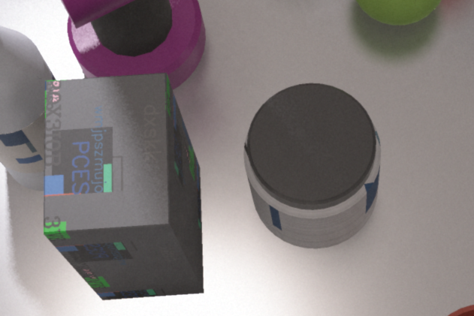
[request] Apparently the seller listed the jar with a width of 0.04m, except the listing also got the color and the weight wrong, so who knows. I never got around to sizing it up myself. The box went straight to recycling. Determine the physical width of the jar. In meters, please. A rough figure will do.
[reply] 0.08m
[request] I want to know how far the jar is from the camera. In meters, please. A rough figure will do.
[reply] 0.73m
